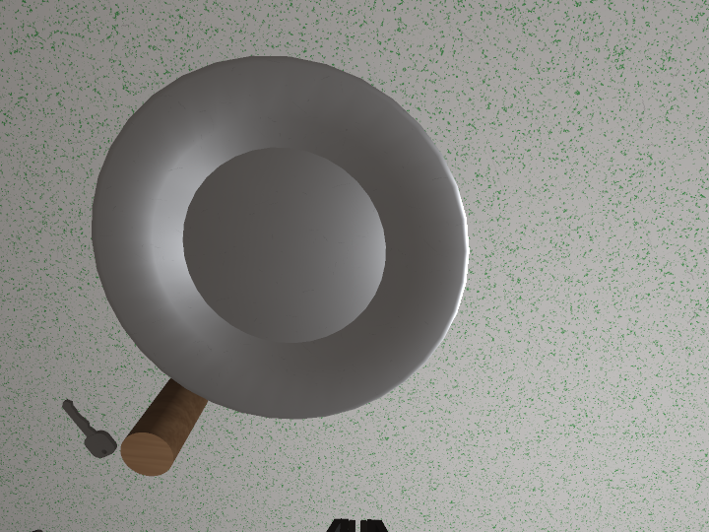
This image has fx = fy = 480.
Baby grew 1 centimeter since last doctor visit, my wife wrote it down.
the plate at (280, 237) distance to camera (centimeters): 29
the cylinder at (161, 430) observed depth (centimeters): 28
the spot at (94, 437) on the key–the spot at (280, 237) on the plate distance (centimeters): 21
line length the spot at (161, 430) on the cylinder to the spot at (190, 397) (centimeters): 4
